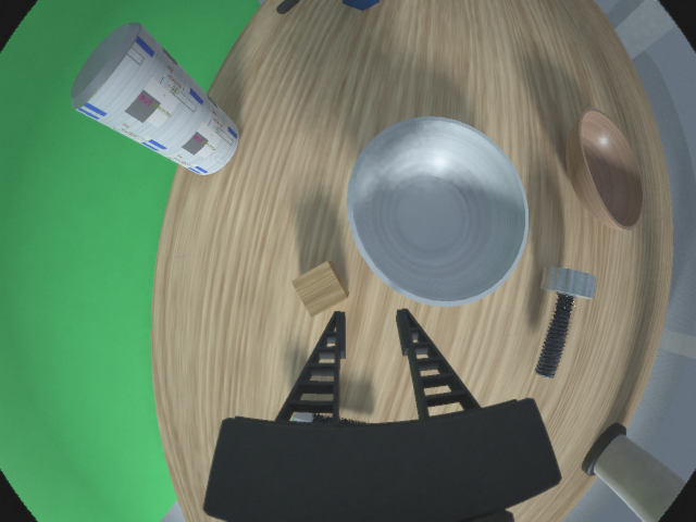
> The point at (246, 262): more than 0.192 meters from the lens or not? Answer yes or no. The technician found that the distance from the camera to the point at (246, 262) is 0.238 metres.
yes
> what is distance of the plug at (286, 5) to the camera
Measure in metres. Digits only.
0.224
